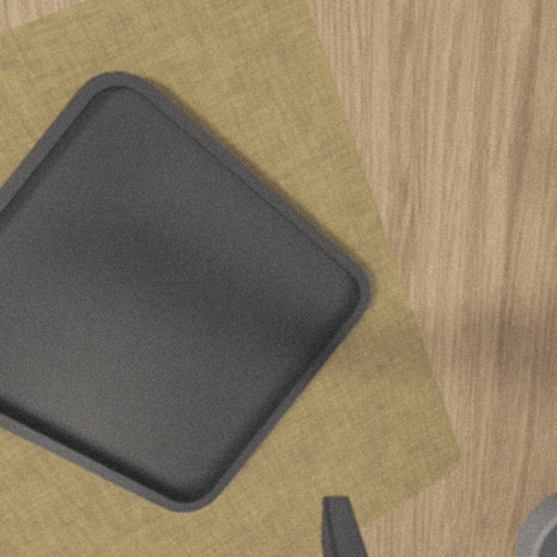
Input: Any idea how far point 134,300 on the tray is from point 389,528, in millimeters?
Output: 289 millimetres.
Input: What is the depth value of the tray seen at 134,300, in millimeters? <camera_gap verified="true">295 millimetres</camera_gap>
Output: 295 millimetres.
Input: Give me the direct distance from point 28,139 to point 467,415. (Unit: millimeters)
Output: 377 millimetres.
